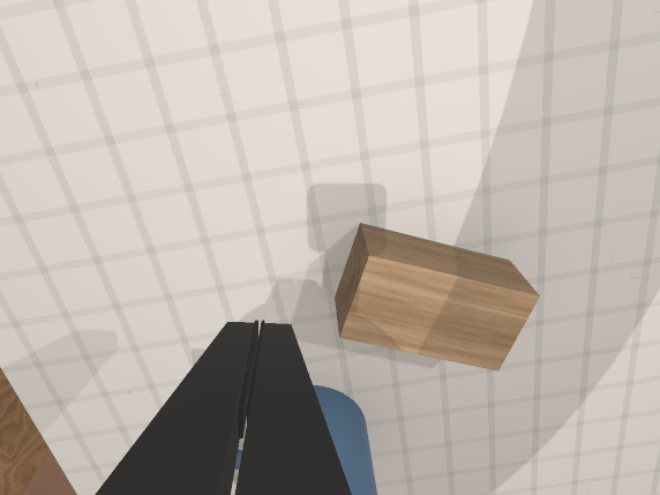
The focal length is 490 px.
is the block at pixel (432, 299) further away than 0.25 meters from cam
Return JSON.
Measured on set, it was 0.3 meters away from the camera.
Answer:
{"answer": true}
